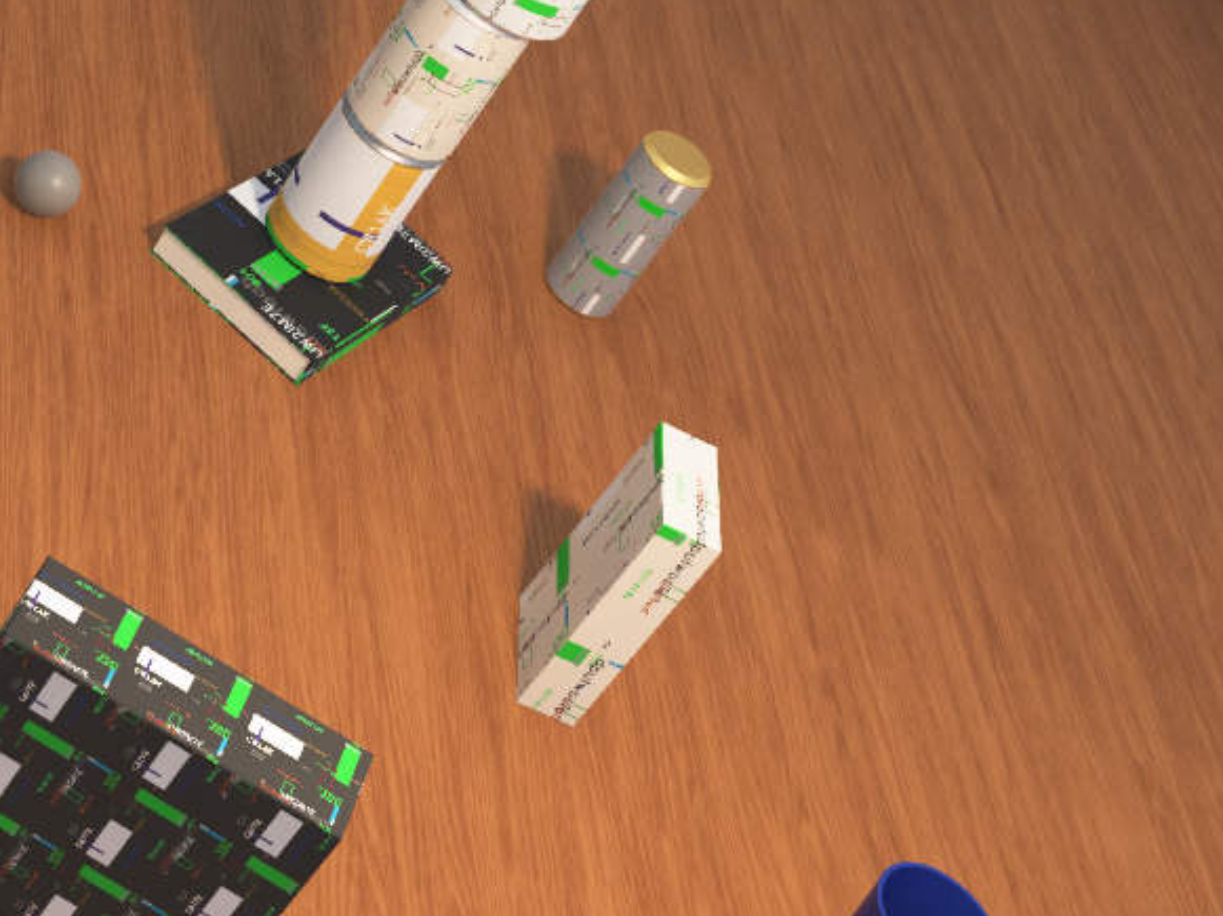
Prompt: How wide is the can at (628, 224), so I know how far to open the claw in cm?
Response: Probably around 5 cm.

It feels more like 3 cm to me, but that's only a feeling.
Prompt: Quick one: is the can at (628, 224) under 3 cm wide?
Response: no

